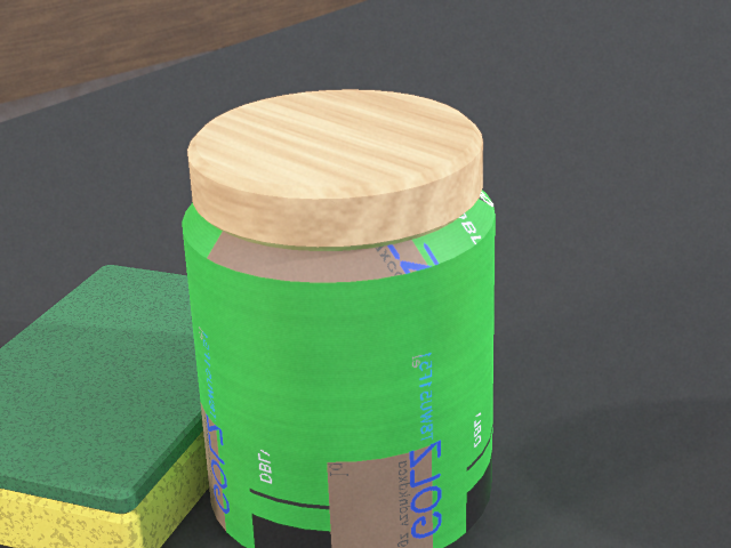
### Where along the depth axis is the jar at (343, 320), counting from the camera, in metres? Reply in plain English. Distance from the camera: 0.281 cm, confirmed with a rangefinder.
That 0.281 cm doesn't fit this picture. I'd estimate 0.281 m.

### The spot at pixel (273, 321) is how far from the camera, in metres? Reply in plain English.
Maybe 0.284 m.

